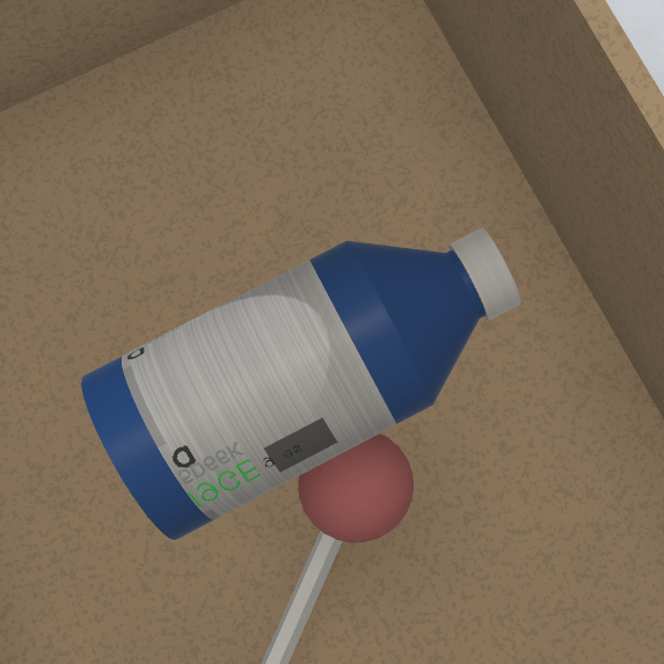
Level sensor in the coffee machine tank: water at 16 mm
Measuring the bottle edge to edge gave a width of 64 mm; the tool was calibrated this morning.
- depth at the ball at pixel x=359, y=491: 482 mm
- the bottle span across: 64 mm
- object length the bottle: 150 mm
